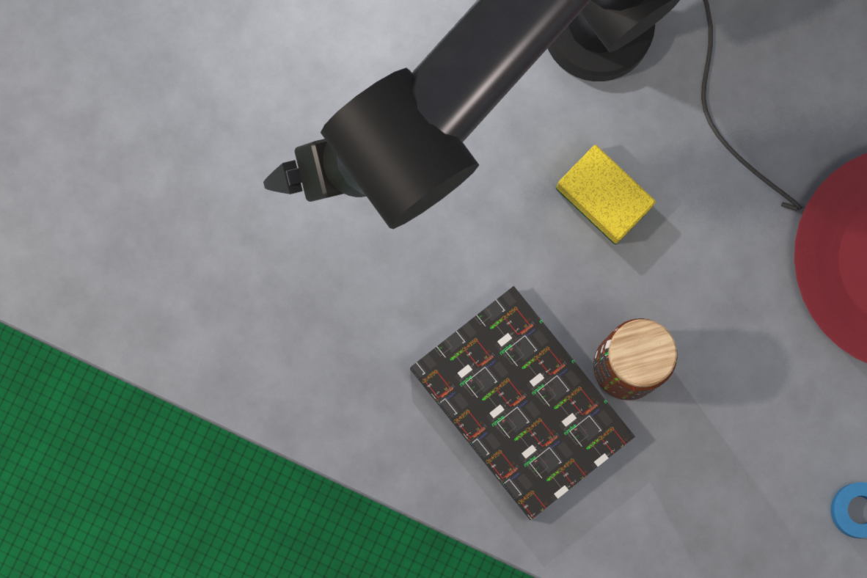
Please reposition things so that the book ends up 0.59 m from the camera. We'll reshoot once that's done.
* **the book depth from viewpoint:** 2.57 m
